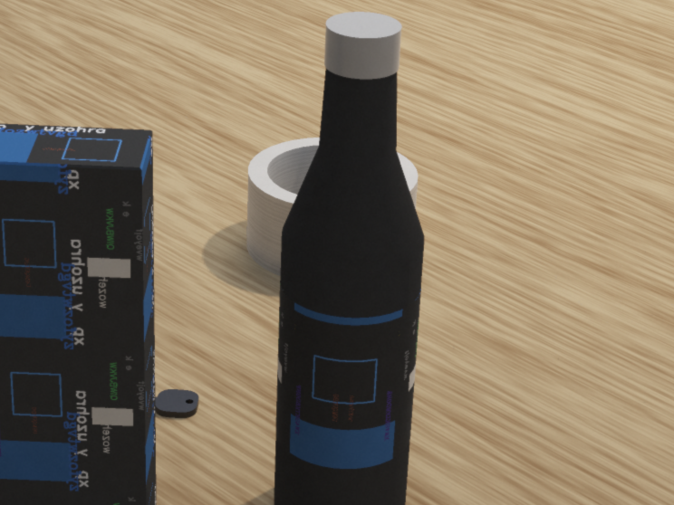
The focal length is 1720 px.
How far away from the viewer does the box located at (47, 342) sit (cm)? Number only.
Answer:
68.4
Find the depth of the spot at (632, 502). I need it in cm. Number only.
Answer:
79.7
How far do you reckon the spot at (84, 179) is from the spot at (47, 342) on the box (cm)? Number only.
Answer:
7.4
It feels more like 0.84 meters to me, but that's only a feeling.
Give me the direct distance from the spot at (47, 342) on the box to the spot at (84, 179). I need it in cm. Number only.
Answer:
7.4
